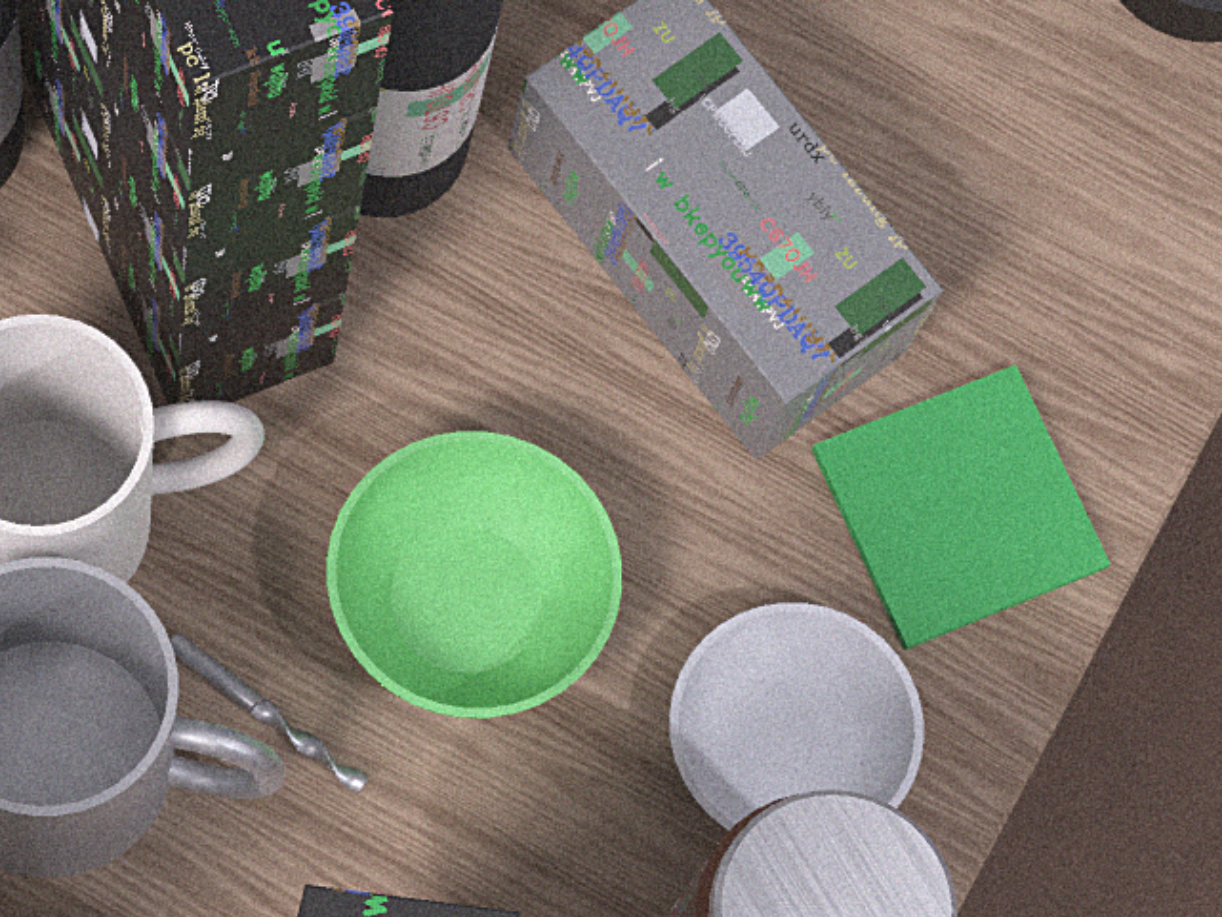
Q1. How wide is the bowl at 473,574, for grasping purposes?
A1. 0.09 meters

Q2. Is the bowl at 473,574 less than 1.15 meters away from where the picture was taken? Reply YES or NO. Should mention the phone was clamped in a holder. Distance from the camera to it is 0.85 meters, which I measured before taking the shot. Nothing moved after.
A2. YES

